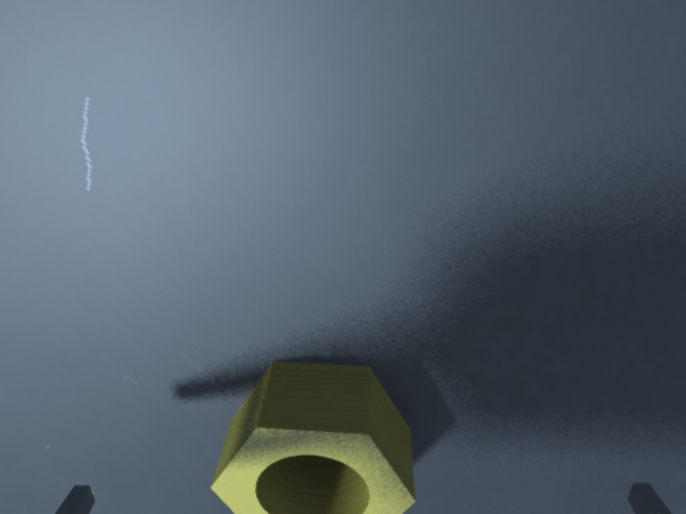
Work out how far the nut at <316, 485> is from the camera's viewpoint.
About 133 mm from the camera.

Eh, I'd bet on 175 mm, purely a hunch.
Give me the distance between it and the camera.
Approximately 133 mm.

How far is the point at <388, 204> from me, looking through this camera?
That's 105 mm.

